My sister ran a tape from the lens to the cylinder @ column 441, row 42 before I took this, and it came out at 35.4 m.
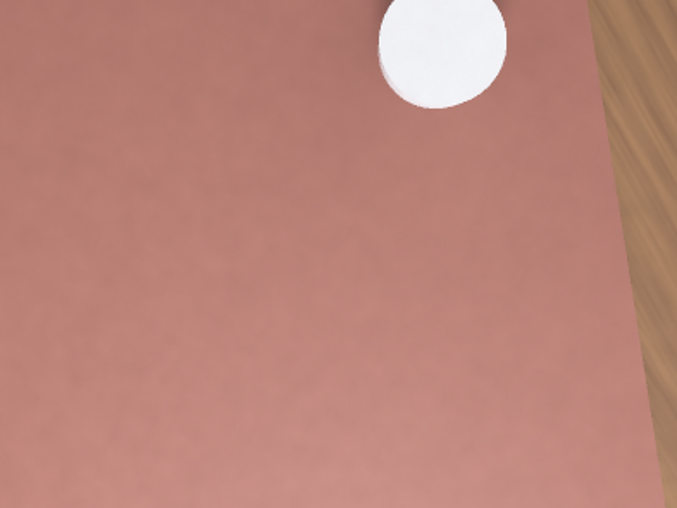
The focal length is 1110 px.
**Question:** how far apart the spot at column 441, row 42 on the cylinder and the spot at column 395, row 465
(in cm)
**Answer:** Around 15.7 cm.

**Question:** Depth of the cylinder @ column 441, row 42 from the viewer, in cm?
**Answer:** I think there's been a mix-up: it looks like 35.4 cm, not 35.4 m.

